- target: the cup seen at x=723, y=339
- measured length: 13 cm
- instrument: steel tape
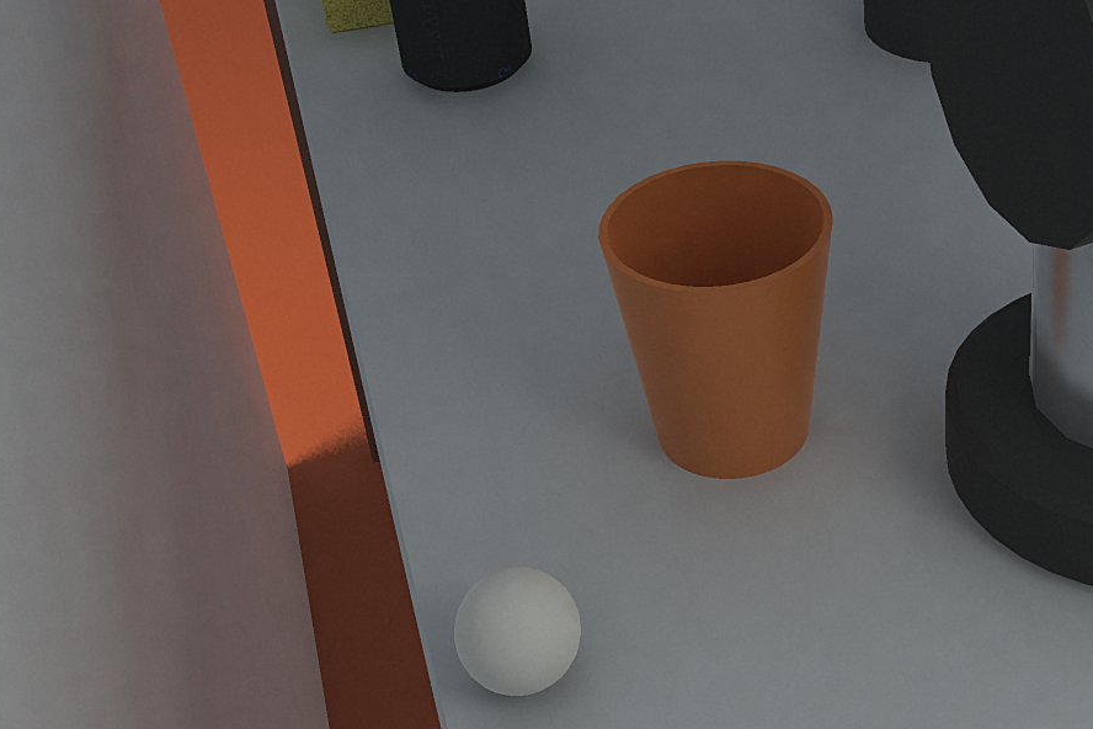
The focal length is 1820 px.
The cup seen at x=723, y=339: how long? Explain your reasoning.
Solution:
Physical span = 13.0 cm (your figure)
So the length is 13.0 cm.
